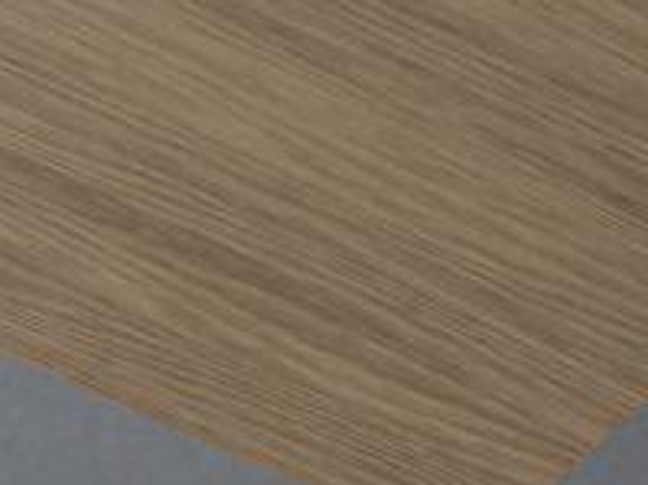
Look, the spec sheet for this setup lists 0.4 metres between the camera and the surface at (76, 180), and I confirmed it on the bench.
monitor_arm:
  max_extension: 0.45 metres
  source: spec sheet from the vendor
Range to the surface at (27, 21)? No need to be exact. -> 0.37 metres
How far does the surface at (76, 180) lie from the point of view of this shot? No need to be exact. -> 0.4 metres
